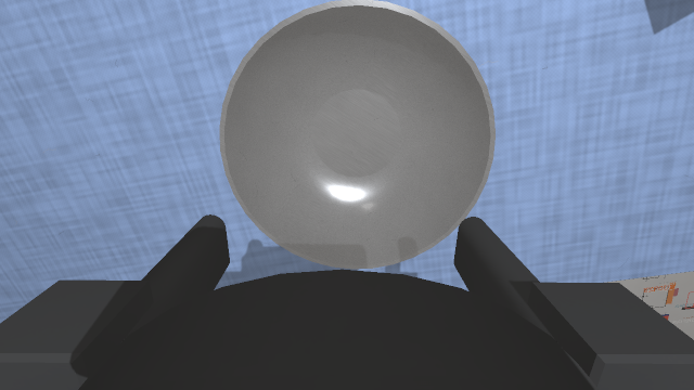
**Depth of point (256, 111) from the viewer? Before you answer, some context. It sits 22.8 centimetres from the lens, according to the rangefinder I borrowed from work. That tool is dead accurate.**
22.8 centimetres

